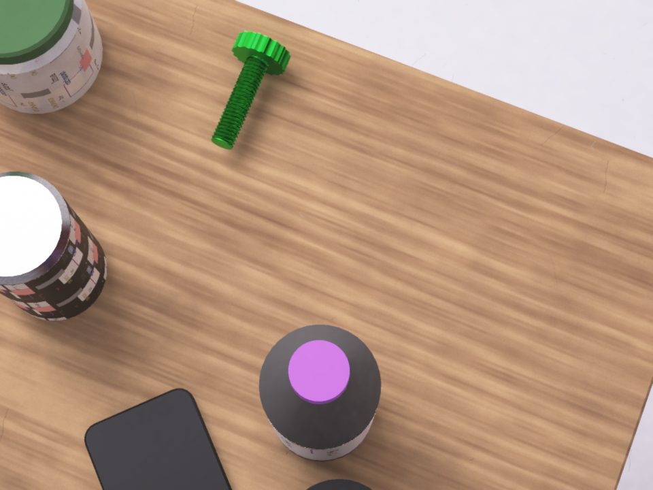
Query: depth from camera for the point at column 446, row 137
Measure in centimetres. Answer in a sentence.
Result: It's about 80.5 cm away.
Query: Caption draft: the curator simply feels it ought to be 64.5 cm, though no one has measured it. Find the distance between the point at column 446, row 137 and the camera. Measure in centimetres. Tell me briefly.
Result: Close to 80.5 cm.
